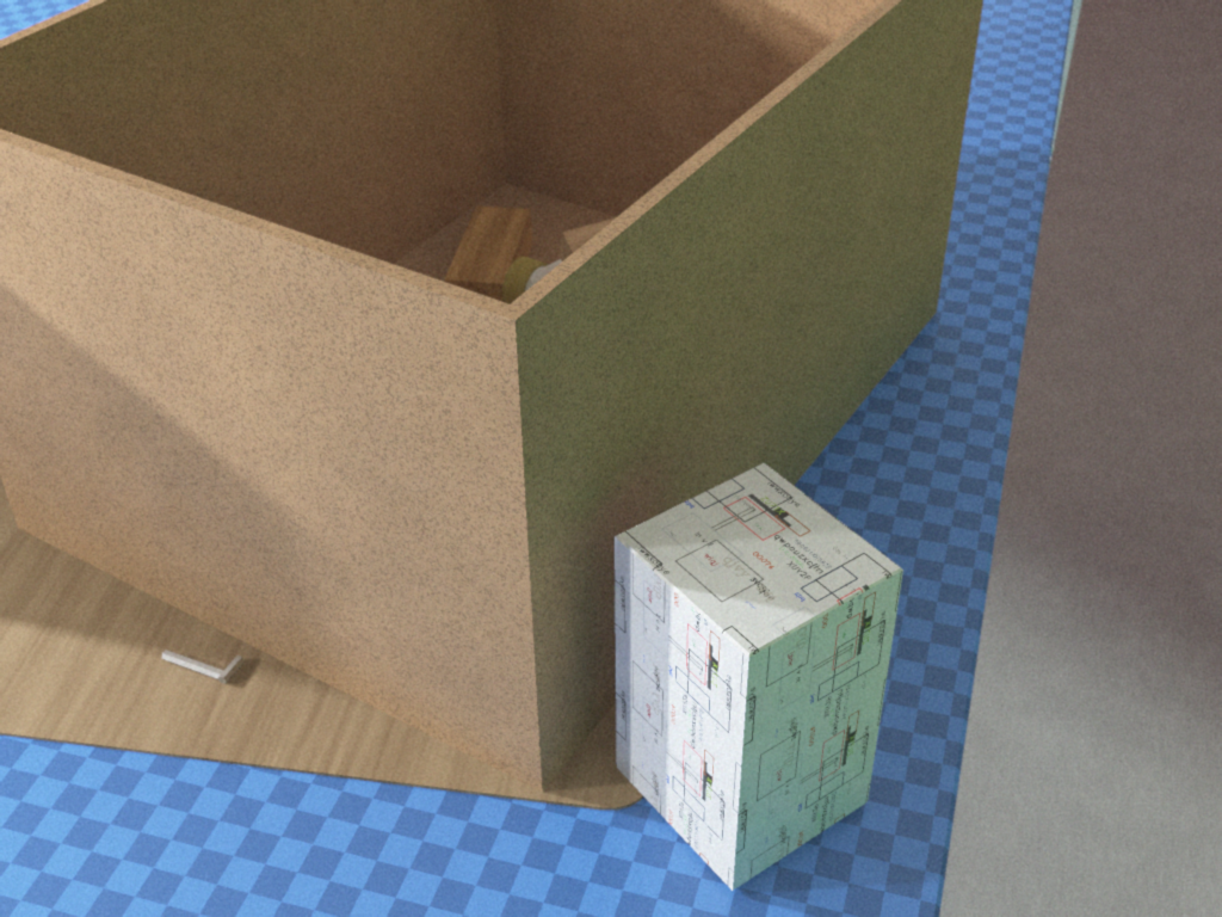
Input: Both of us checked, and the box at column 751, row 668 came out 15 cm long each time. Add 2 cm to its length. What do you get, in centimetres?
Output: 17 cm
